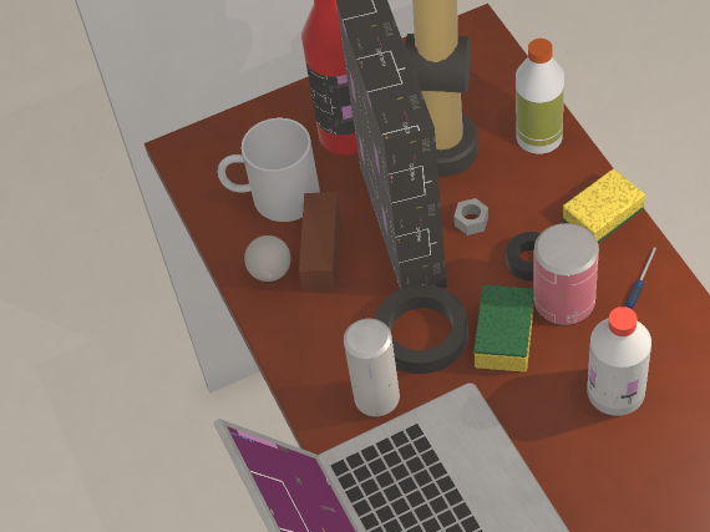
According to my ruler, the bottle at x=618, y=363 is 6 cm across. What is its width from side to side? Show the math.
Real size = 6.0 cm (your figure)
No estimate is needed, so the answer is 6.0 cm.
